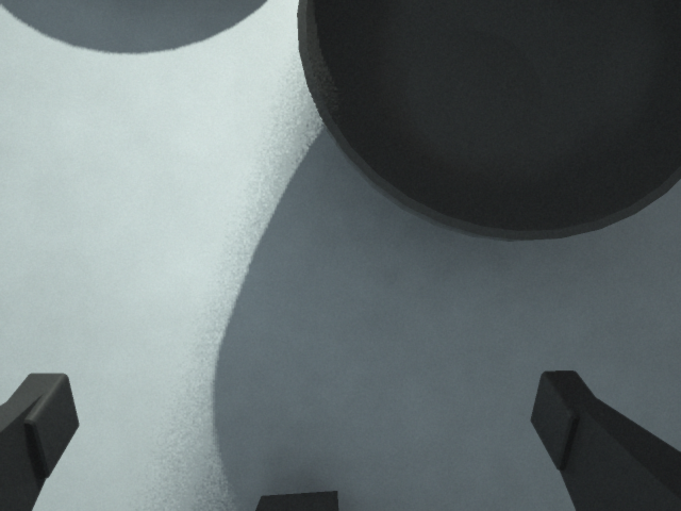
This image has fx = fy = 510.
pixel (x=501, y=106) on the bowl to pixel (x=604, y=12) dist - 0.055 meters
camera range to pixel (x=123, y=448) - 0.204 meters
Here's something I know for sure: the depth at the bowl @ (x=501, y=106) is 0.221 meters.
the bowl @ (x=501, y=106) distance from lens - 0.221 meters
